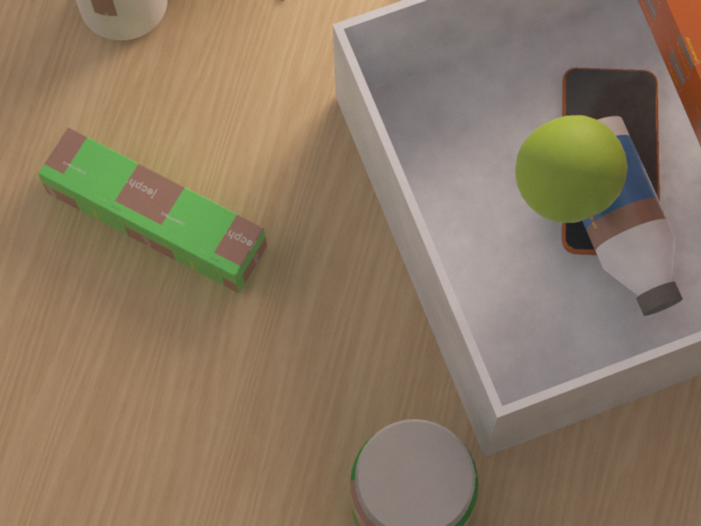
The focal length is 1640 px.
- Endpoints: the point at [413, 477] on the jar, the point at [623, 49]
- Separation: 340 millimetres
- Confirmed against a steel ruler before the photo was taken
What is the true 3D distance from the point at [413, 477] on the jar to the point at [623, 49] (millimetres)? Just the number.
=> 340
